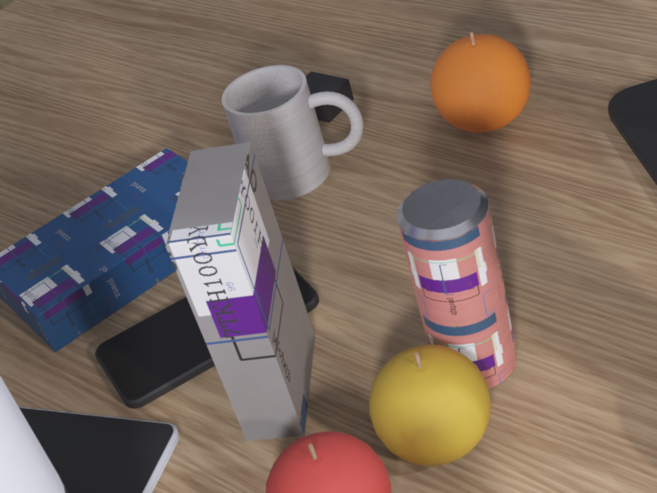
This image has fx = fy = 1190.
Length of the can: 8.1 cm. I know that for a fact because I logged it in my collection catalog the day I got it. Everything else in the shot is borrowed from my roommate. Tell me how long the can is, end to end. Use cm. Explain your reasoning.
True size ≈ 8.1 cm (from the question)
So the length is 8.1 cm.
